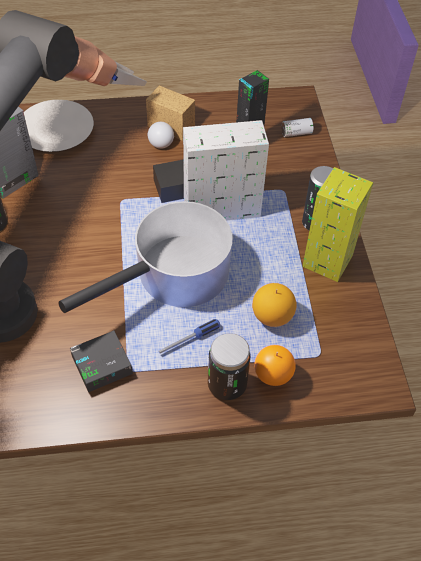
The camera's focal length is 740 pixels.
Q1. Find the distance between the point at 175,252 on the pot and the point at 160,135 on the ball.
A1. 0.281 metres

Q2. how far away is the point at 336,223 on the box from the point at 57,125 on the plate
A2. 0.682 metres

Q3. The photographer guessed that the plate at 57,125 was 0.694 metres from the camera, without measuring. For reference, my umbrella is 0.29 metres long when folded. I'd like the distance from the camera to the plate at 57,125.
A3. 1.586 metres

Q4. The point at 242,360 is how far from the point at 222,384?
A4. 0.064 metres

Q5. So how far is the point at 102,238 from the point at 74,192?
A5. 0.135 metres

